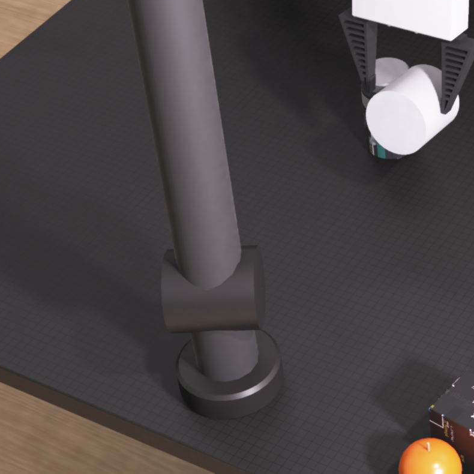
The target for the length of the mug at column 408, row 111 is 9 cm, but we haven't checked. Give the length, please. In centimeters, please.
11 cm
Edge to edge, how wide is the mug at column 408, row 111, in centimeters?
7 cm
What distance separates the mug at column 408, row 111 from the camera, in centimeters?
172 cm
